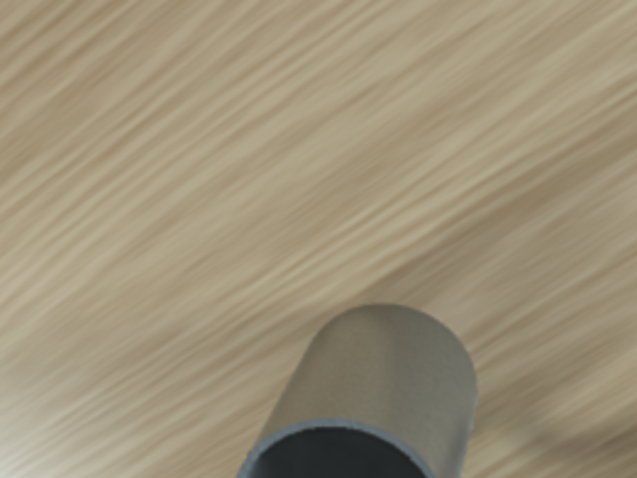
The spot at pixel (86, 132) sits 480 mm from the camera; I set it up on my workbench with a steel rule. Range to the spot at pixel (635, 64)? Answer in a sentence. Relative to the camera, the spot at pixel (635, 64) sits at a depth of 430 mm.
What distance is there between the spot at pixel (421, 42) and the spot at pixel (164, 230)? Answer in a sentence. As the crow flies, the spot at pixel (421, 42) to the spot at pixel (164, 230) is 123 mm.
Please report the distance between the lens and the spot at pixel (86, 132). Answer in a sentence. The spot at pixel (86, 132) is at a depth of 480 mm.
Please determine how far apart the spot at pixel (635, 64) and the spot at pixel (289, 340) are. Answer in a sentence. In the real scene, the spot at pixel (635, 64) and the spot at pixel (289, 340) are separated by 169 mm, point to point.
